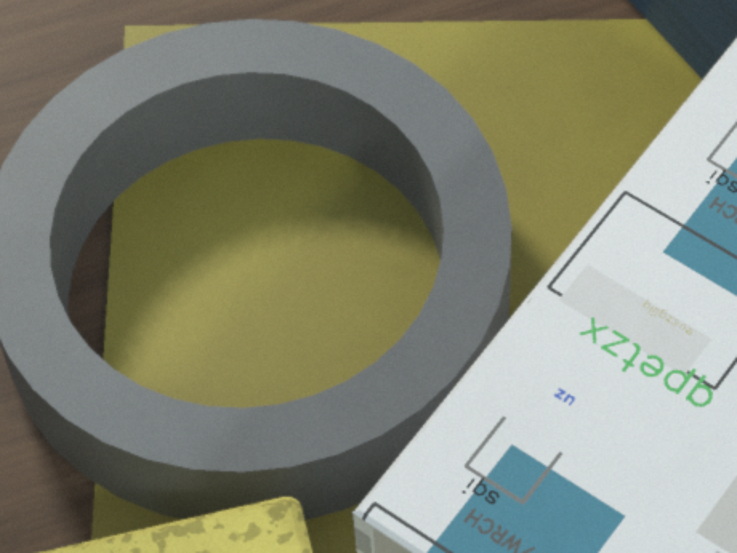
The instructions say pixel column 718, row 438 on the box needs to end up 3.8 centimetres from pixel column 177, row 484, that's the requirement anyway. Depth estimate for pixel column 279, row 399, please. 48 centimetres
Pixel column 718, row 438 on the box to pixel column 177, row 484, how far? 10.9 centimetres
